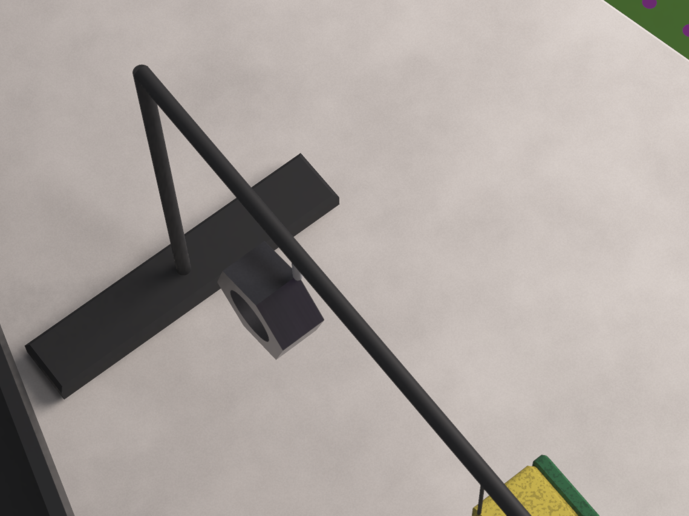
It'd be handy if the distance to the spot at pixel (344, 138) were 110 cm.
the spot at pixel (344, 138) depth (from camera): 104 cm
